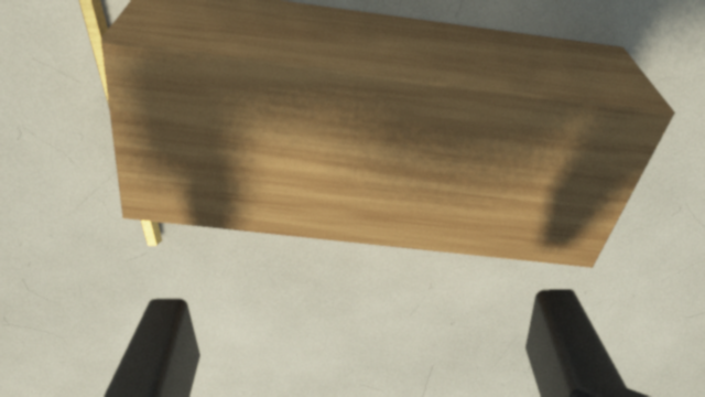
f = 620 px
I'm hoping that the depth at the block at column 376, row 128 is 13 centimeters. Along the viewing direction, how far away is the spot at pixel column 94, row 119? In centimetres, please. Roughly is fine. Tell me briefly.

Close to 15 centimeters.

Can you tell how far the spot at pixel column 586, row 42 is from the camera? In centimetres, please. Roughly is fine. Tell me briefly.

It's about 14 centimeters away.

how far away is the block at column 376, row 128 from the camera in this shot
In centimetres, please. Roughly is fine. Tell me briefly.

Estimated at 12 centimeters.

